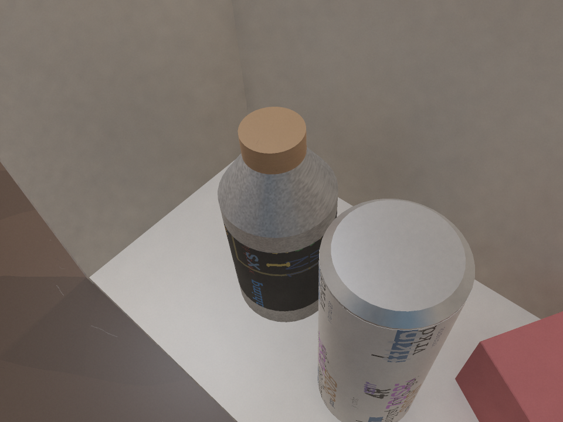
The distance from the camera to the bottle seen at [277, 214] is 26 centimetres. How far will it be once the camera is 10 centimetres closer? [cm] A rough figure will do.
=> 16
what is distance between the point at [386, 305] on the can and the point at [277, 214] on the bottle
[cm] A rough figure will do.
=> 10
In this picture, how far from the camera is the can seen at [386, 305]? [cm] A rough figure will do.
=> 18
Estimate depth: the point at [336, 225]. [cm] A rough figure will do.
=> 20
